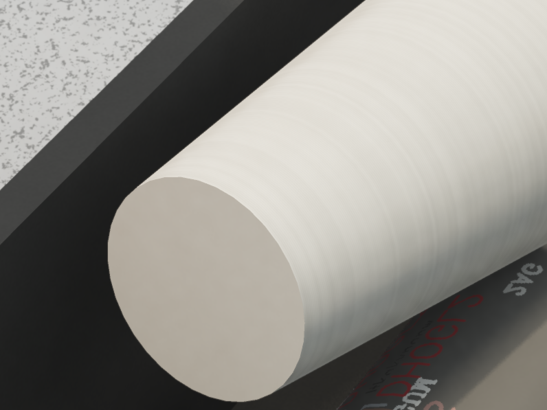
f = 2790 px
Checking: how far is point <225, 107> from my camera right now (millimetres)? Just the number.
613
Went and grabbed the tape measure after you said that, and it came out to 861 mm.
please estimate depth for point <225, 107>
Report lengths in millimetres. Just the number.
861
